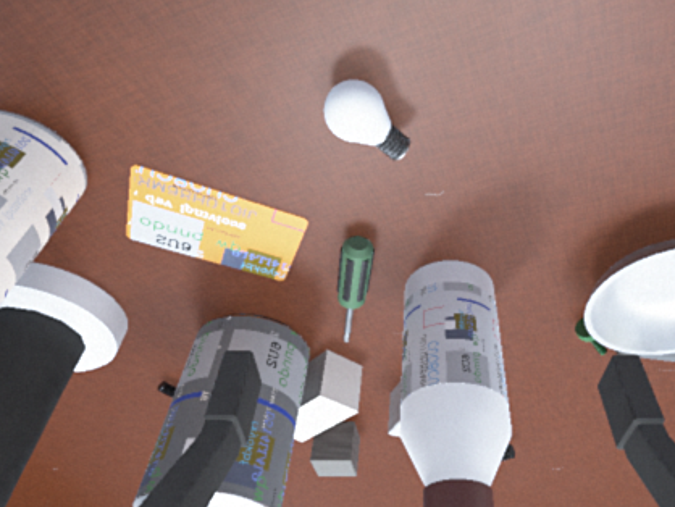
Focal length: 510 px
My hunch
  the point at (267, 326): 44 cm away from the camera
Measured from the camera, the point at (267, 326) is 32.4 cm away.
